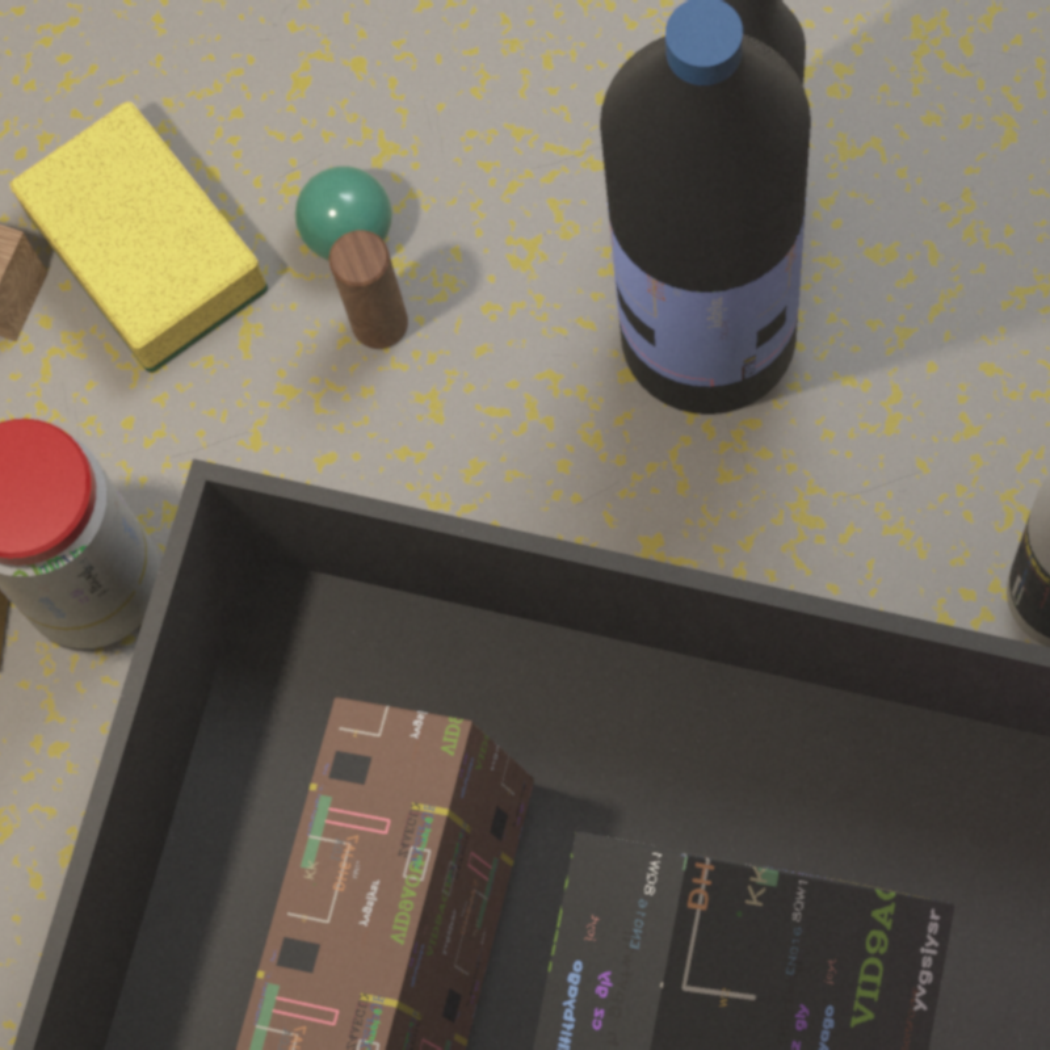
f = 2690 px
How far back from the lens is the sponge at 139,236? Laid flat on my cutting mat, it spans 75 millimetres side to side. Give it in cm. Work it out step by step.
Real size = 7.5 cm, as given
Opposite edges: (79, 282), (200, 189)
Size in pixels = √((200 - 79)² + (282 - 189)²) = 153 px
Distance from the camera = focal length · real size / size in pixels = 2690 · 7.5 / 153 = 131.9 cm
